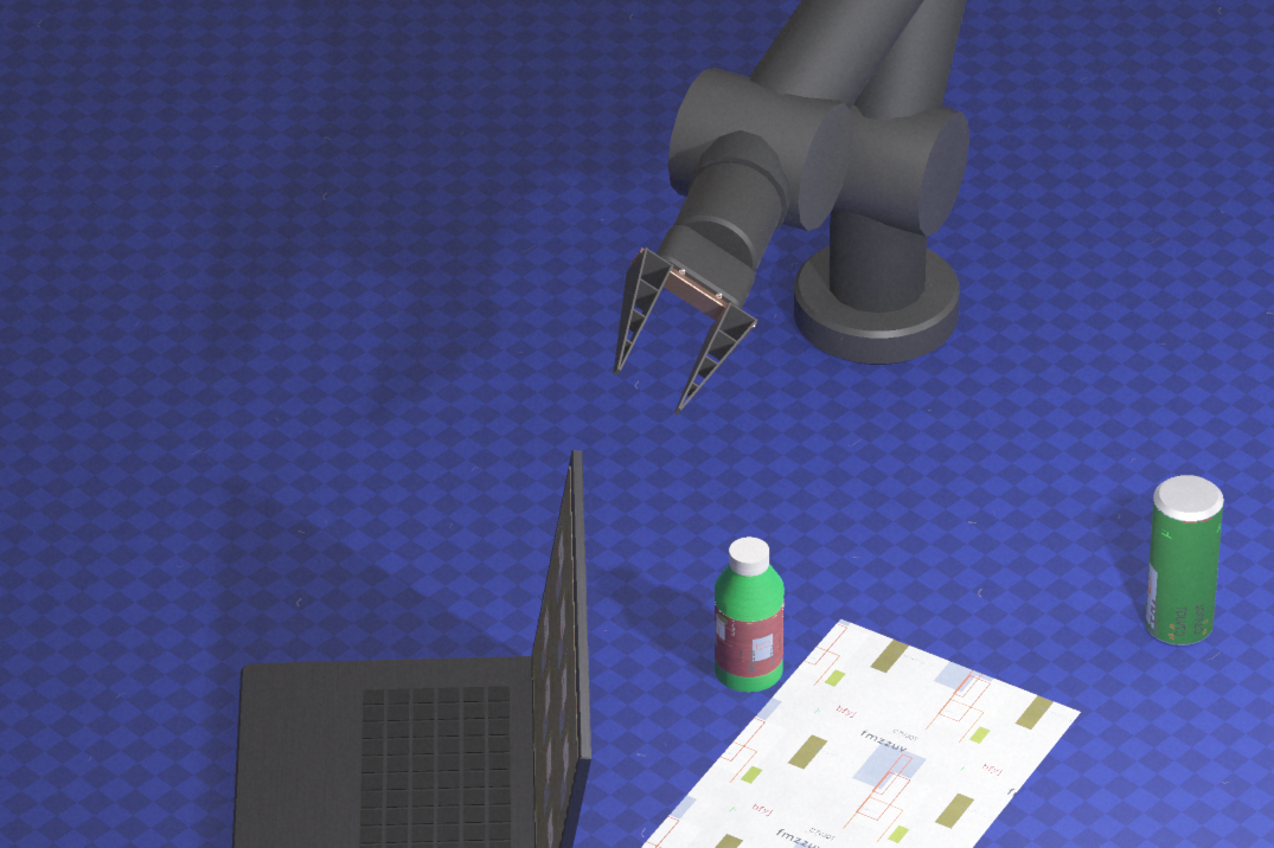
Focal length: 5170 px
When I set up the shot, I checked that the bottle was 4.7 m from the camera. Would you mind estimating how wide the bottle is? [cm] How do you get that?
Distance = 470.0 cm (from the question)
Endpoints: (715, 614), (782, 614)
Apparent size = 782 − 715 = 67 px
Actual size = distance × apparent size / focal length = 470.0 × 67 / 5170 = 6.1 cm
